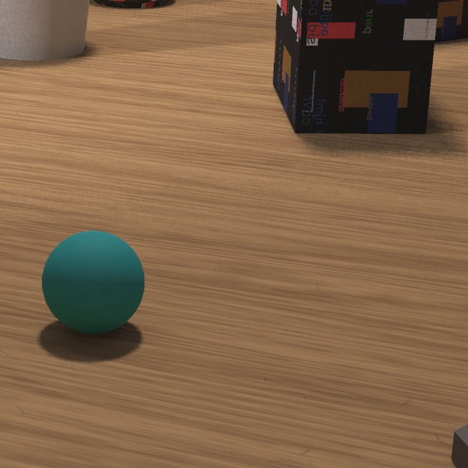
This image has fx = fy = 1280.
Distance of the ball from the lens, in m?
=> 0.39 metres from the camera.
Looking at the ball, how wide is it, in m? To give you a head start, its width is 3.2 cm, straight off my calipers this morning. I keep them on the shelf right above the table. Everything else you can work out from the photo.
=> 0.032 metres, as you mentioned.
